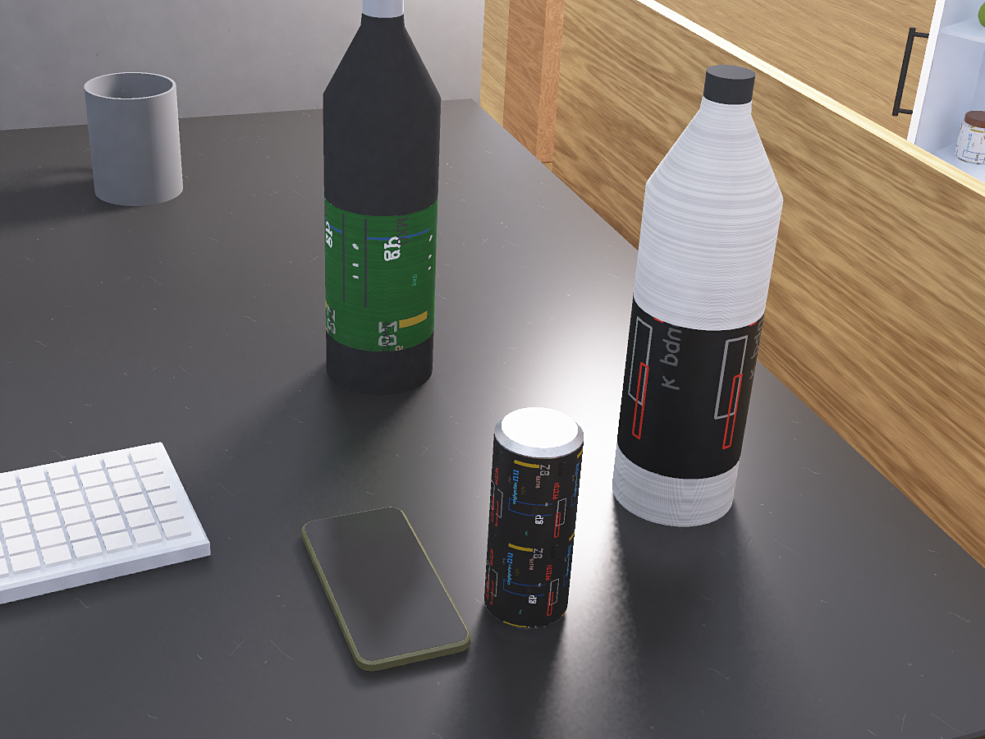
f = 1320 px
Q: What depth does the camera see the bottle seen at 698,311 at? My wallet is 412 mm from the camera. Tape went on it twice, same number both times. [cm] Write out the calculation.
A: True span ≈ 8.6 cm
Edges: (635, 284), (765, 306)
Span in the image = √((765 - 635)² + (306 - 284)²) = 132 px
Depth = focal length × true span / span in the image = 1320 × 8.6 / 132 = 86.0 cm
